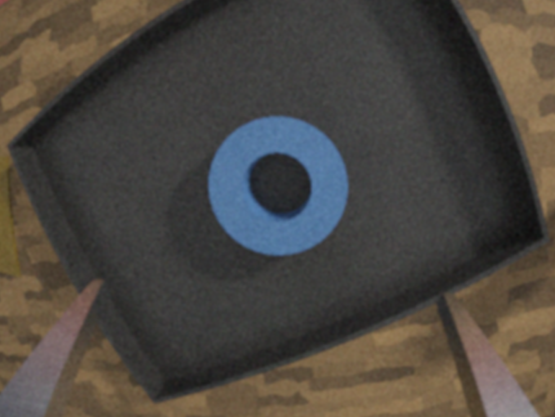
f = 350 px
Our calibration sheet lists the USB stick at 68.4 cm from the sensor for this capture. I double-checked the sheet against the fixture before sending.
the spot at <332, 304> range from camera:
18.8 cm
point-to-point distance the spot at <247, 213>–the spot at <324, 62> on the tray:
8.3 cm
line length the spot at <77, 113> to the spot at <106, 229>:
7.3 cm
